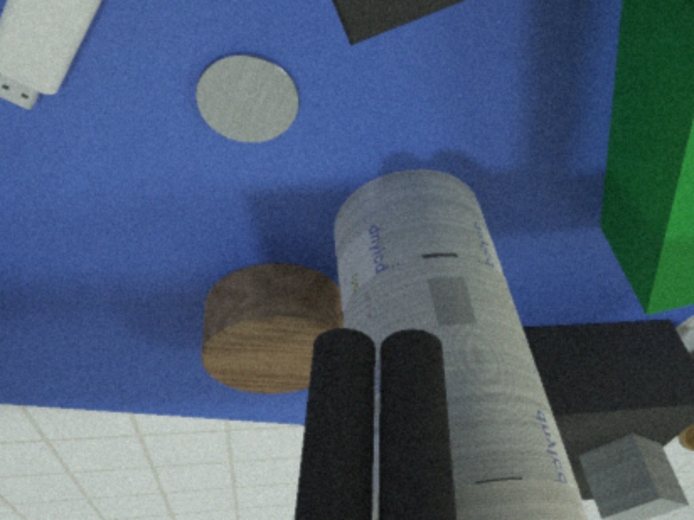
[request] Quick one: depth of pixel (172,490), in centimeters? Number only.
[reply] 32.7
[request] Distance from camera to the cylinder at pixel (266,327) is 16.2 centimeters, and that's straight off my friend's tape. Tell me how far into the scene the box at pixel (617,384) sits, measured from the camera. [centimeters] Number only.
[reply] 20.2
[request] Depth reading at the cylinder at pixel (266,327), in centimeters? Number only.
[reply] 16.2
